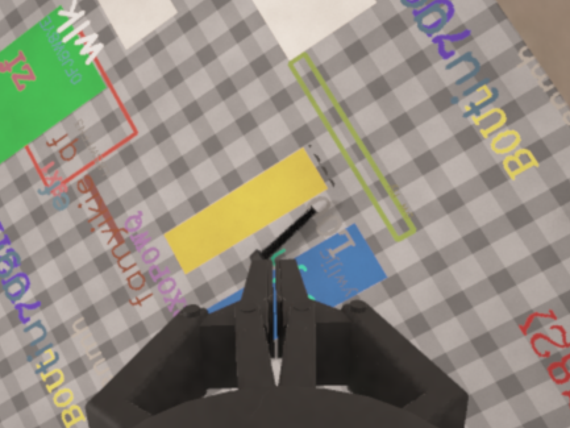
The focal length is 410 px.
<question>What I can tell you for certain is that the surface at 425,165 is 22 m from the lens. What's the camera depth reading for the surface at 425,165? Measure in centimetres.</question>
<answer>22 m can't be right. It looks like about 21.8 centimetres.</answer>
